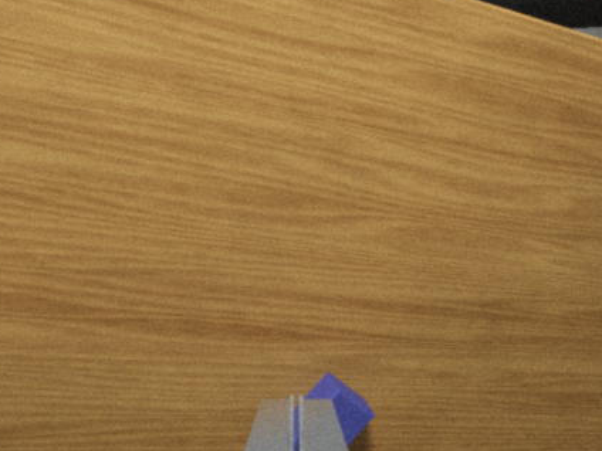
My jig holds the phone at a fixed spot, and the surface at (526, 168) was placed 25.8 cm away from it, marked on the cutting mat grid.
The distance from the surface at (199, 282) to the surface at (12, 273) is 6.9 cm.
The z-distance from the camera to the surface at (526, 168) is 25.8 cm.
